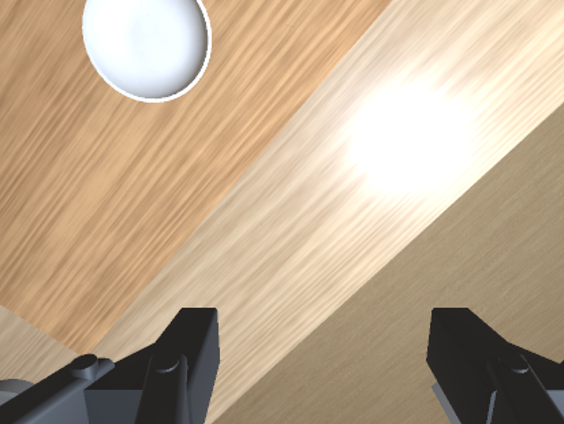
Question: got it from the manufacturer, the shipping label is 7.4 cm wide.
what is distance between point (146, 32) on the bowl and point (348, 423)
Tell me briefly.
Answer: The distance is about 130.2 cm.

